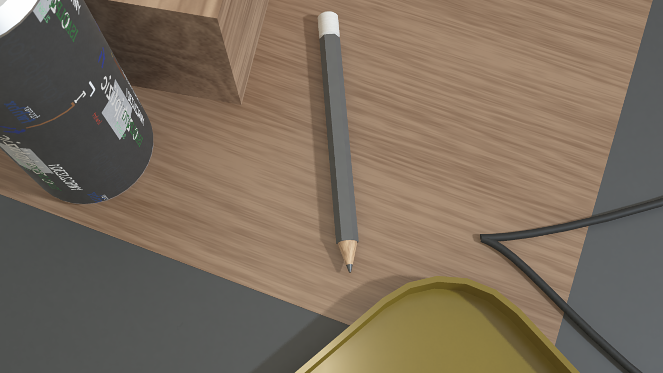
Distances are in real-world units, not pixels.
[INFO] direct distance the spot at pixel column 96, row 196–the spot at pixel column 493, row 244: 0.161 m
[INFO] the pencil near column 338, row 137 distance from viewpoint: 0.332 m
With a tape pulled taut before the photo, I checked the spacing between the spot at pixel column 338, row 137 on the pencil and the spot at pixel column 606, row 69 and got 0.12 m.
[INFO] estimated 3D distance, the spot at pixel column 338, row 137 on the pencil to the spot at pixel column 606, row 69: 0.12 m
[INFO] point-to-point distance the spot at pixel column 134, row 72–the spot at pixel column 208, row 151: 0.044 m
